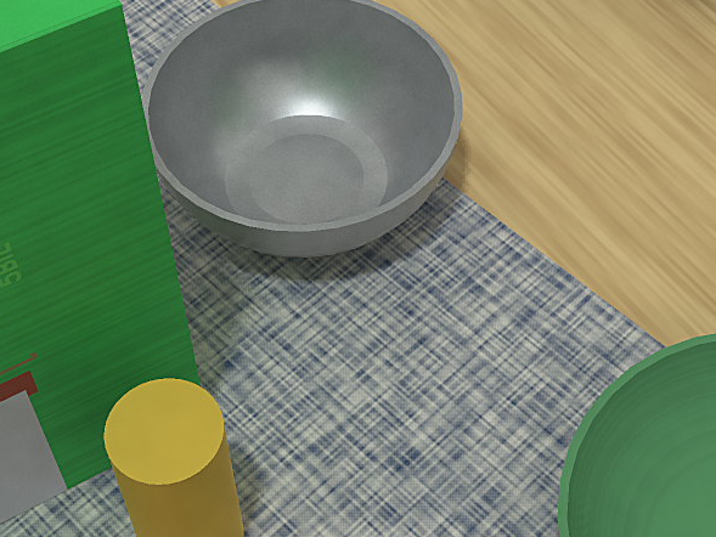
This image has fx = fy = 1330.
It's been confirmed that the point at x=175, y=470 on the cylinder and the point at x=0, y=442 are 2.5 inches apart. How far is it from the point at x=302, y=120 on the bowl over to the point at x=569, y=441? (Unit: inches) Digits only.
6.3
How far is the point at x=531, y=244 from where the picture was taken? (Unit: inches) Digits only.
18.5
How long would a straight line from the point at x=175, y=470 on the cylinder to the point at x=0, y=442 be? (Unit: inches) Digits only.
2.5
